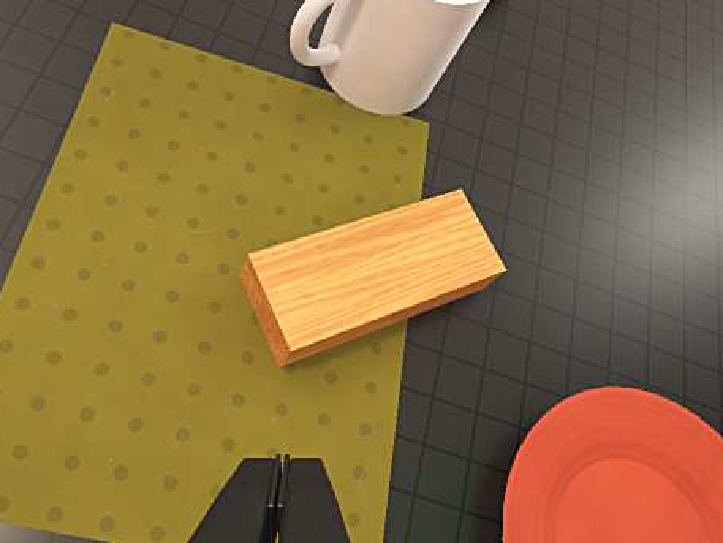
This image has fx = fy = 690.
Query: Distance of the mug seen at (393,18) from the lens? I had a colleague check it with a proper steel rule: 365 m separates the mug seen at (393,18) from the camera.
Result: It looks closer to 365 millimeters, so I'd double-check that 365 m.
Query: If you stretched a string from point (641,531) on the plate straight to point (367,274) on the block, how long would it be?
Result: roughly 196 millimeters
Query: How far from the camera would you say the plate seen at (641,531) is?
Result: I'd say 368 millimeters.
